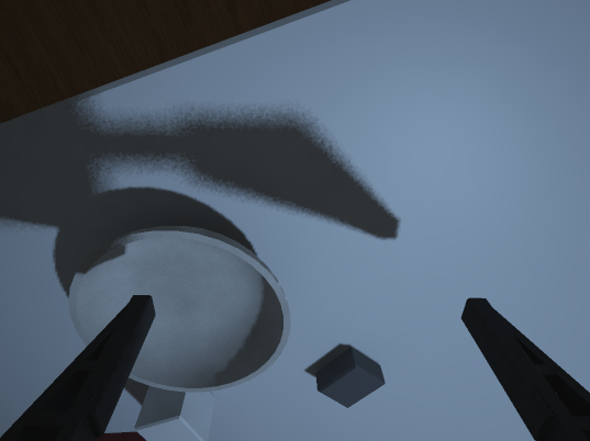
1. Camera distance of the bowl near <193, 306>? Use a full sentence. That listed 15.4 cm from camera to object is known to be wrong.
Seen from the camera, the bowl near <193, 306> lies at a depth of 17.4 cm.
